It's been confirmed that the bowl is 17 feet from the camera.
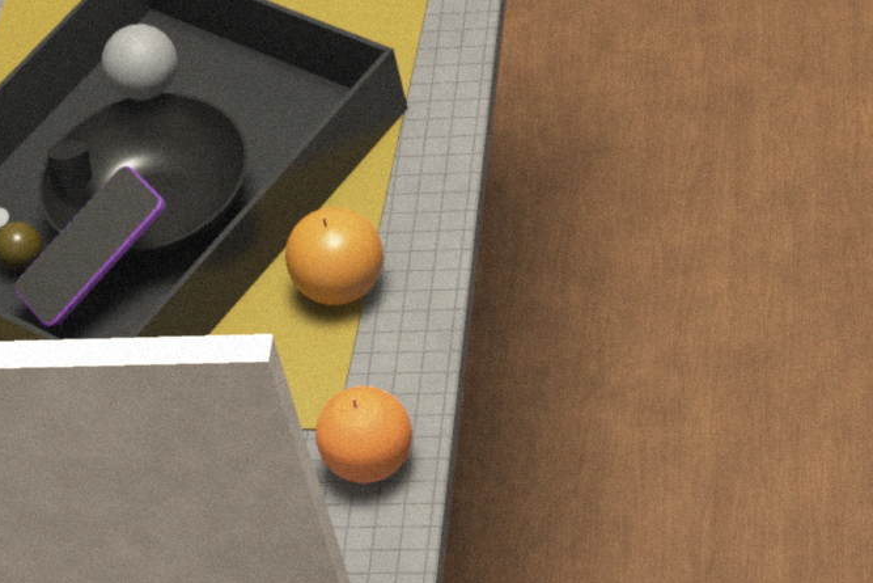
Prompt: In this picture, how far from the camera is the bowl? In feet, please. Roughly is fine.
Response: The depth is 17 feet.

